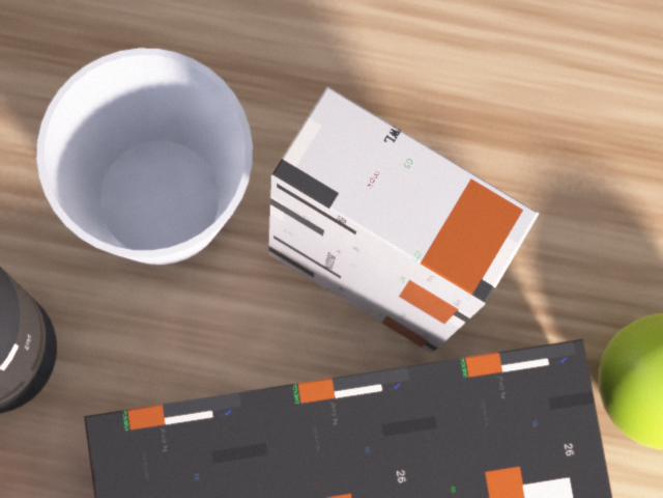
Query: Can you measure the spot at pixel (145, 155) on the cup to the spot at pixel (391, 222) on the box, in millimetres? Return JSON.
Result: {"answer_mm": 210}
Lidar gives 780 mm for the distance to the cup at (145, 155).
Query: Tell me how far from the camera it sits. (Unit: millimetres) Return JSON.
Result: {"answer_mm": 780}
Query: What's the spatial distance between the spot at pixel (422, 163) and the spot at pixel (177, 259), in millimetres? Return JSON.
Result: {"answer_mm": 192}
